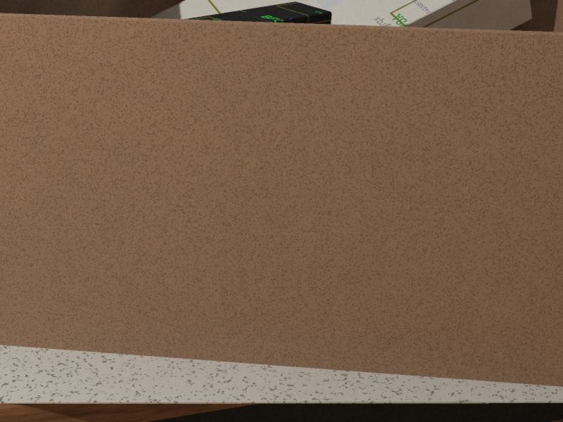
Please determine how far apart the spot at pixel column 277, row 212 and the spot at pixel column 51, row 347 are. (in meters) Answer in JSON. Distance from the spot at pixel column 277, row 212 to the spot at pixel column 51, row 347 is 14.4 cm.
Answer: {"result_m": 0.144}
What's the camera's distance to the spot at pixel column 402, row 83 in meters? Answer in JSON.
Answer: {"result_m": 0.437}
